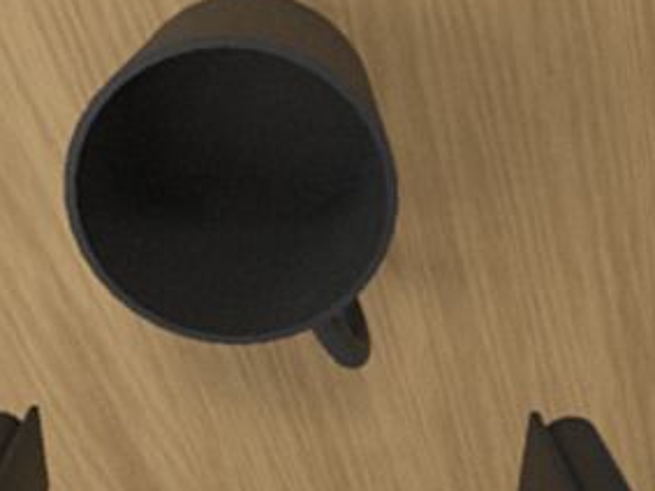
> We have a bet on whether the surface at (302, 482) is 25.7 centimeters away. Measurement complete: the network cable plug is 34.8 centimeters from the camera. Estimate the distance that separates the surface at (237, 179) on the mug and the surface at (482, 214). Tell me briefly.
About 9.6 centimeters, straight-line.
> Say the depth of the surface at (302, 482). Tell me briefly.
Depth: 35.6 centimeters.
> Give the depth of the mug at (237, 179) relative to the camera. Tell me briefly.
About 28.5 centimeters.
